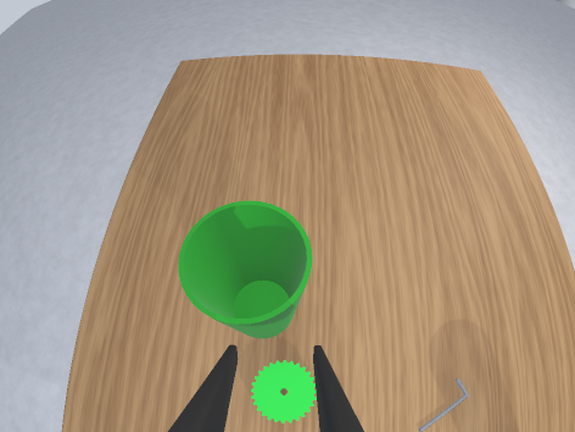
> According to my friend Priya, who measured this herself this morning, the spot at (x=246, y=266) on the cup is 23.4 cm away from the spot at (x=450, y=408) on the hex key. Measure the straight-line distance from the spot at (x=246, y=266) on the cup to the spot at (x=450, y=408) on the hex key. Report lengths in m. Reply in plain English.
The distance from the spot at (x=246, y=266) on the cup to the spot at (x=450, y=408) on the hex key is 0.234 m.
